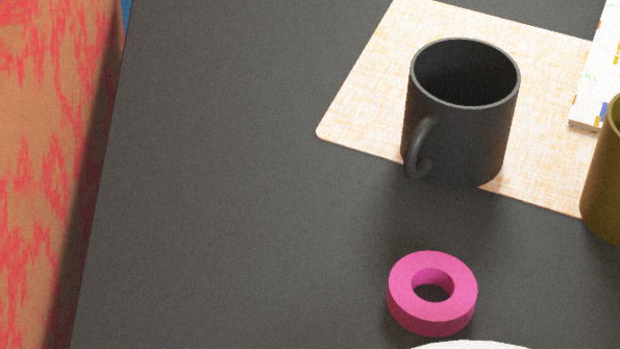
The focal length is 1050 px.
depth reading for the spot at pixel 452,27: 1.023 metres
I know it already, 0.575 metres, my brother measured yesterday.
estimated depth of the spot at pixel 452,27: 0.575 metres
